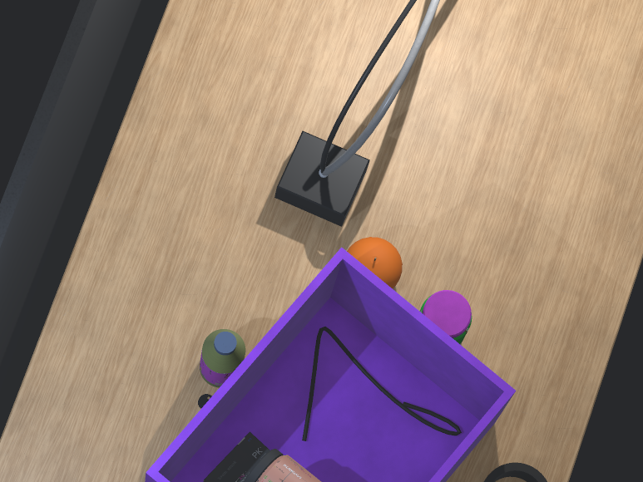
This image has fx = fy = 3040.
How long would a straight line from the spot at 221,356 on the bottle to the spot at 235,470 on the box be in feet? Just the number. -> 0.6
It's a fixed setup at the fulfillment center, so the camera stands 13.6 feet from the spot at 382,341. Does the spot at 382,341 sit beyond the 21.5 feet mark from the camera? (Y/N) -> N
